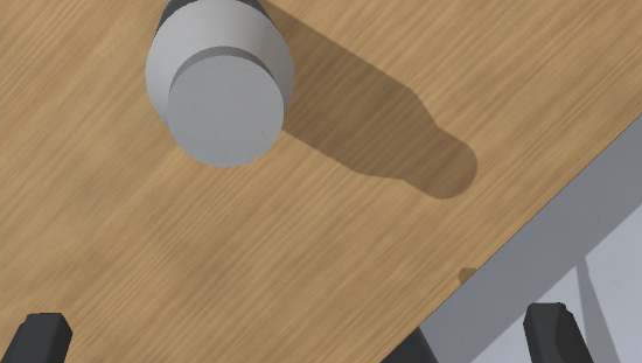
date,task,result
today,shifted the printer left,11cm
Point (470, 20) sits 31cm from the camera.
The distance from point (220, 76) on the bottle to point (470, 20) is 18cm.
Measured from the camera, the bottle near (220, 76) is 17cm away.
